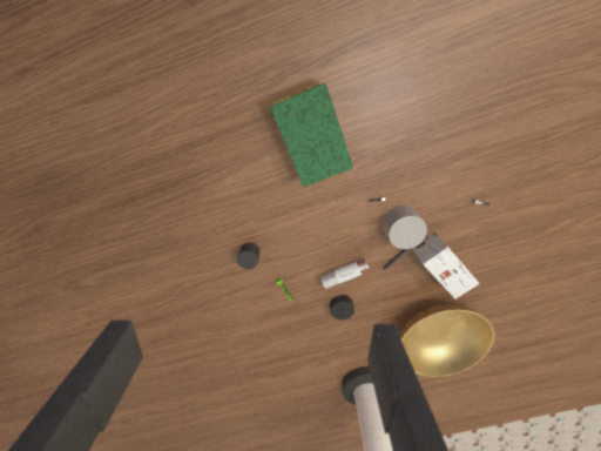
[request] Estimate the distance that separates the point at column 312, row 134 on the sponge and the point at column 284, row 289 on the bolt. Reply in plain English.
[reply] approx 240 mm
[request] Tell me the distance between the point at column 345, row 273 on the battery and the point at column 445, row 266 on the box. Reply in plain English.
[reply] The distance is about 132 mm.
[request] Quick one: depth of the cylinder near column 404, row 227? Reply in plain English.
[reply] Estimated at 385 mm.
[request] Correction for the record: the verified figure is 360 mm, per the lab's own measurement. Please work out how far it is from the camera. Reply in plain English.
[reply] The camera is 360 mm from the cylinder near column 404, row 227.
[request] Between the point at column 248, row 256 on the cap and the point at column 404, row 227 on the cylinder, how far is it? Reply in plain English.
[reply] 195 mm
